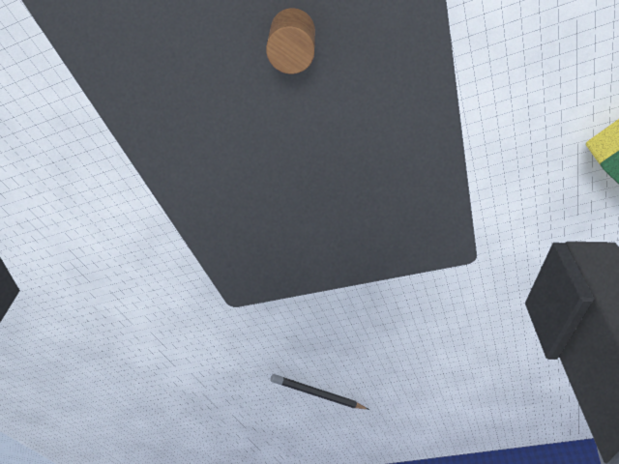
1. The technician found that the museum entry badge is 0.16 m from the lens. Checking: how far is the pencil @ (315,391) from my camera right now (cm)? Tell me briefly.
63.2 centimeters, roughly.
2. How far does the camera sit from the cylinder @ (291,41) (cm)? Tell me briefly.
29.7 centimeters.
